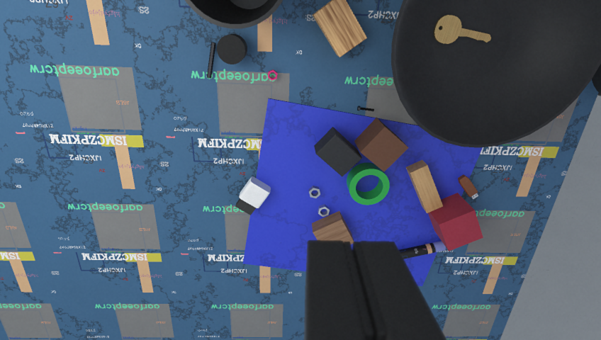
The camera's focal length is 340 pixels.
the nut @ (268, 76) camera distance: 355 mm.
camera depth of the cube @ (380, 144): 355 mm.
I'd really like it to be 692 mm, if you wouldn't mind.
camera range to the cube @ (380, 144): 355 mm.
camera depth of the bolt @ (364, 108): 375 mm.
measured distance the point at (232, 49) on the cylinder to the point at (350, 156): 163 mm.
